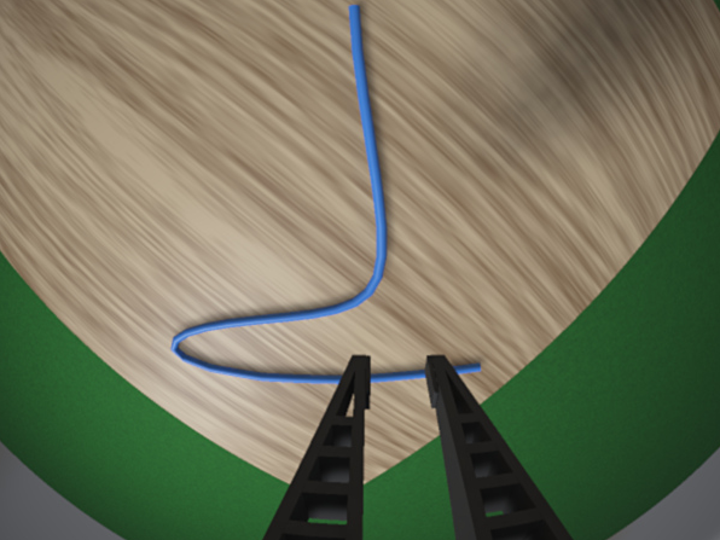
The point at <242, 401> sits 22 centimetres from the camera.
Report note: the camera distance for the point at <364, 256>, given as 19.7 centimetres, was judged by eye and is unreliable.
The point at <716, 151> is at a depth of 94.6 centimetres.
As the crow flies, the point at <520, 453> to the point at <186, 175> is 200.4 centimetres.
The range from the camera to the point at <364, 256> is 18 centimetres.
